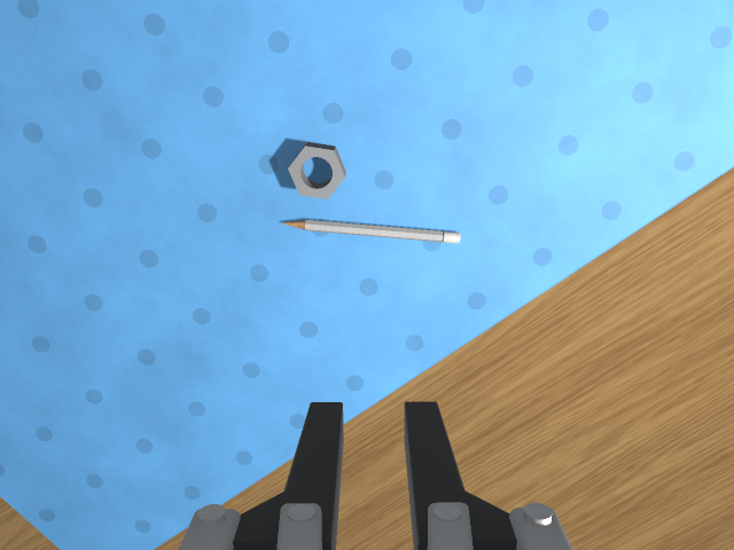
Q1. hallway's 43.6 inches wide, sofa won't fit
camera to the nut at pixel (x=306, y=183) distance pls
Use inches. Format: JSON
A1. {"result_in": 17.3}

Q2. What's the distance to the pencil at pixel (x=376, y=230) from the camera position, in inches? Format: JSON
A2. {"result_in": 18}

